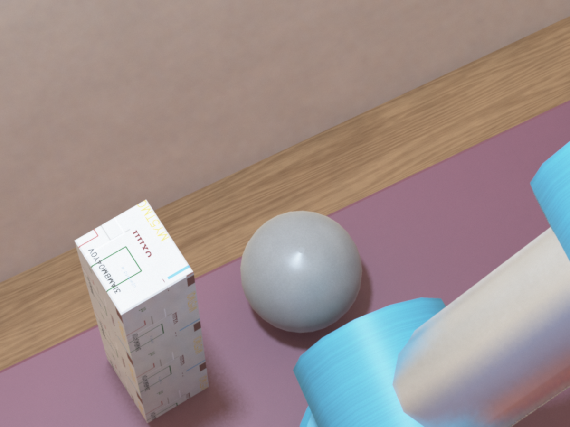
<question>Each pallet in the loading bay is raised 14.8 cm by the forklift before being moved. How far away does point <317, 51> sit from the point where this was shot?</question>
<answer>181.2 cm</answer>
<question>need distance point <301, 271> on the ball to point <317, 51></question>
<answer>73.8 cm</answer>
